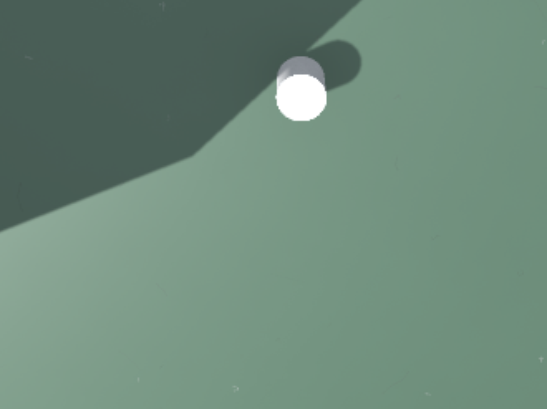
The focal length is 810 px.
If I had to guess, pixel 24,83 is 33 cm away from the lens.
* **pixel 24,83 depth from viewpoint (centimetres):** 25
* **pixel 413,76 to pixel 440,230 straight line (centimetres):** 6
